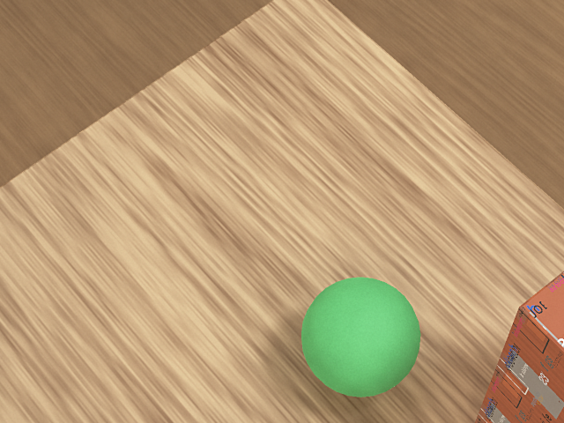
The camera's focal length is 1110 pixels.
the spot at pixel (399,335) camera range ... 50.3 cm.
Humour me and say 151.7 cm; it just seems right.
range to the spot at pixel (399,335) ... 50.3 cm.
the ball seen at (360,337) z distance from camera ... 49.8 cm.
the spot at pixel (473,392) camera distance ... 54.1 cm.
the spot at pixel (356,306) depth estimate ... 50.4 cm.
